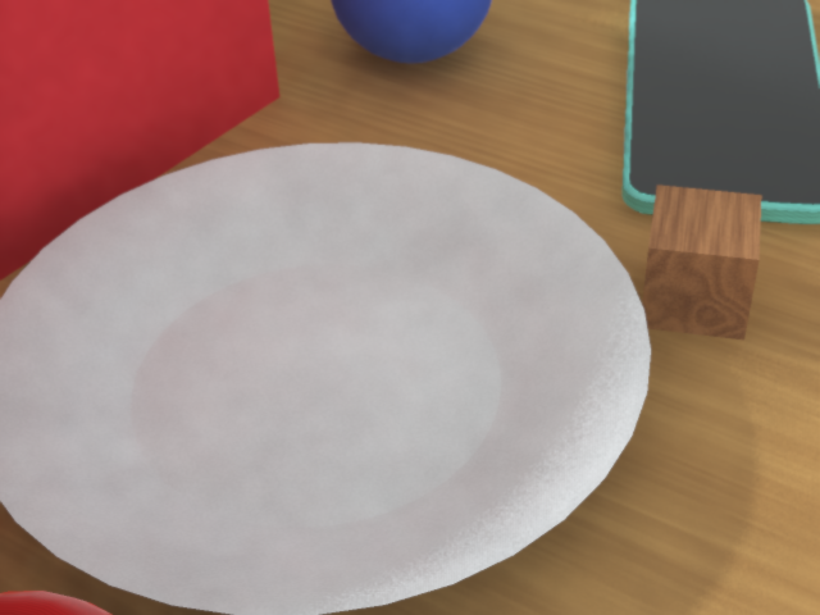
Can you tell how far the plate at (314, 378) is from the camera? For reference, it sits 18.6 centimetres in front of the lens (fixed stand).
18.6 centimetres.
